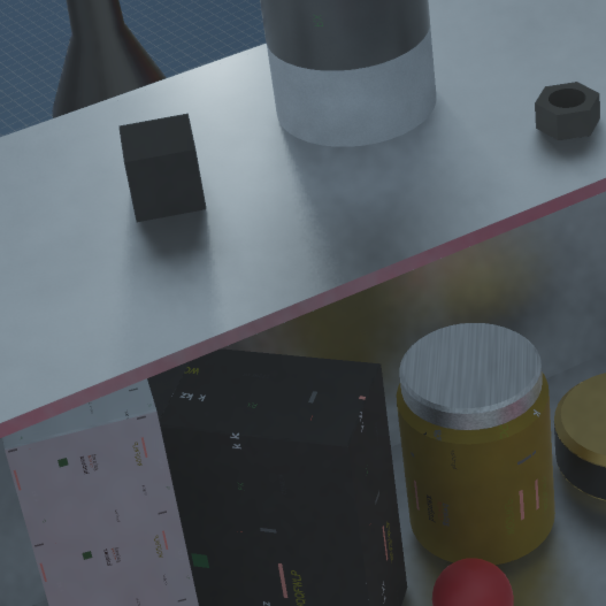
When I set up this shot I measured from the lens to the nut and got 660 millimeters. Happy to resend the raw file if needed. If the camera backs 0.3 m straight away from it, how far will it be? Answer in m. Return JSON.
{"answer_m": 0.96}
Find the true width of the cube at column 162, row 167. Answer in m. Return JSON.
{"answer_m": 0.025}
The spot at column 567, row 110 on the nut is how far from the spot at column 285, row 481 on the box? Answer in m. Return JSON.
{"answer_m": 0.188}
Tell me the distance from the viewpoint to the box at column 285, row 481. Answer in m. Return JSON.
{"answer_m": 0.726}
